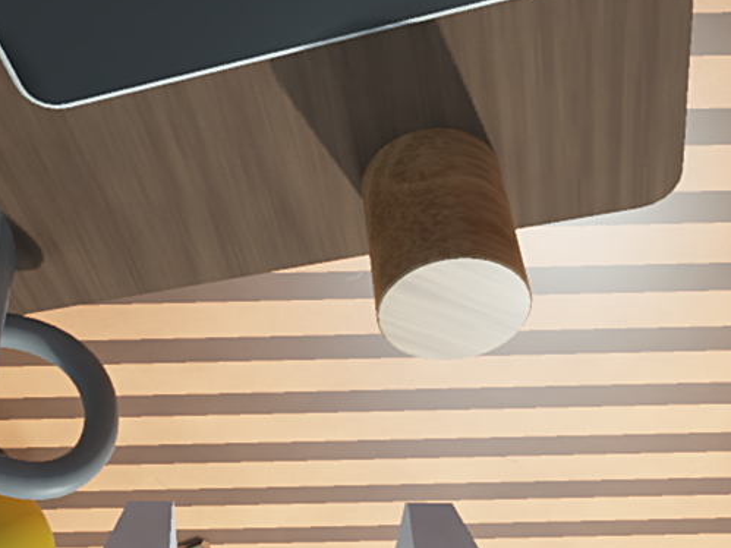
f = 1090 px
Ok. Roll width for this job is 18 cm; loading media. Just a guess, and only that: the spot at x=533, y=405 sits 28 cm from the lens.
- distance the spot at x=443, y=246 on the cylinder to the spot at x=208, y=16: 8 cm
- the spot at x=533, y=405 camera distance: 38 cm
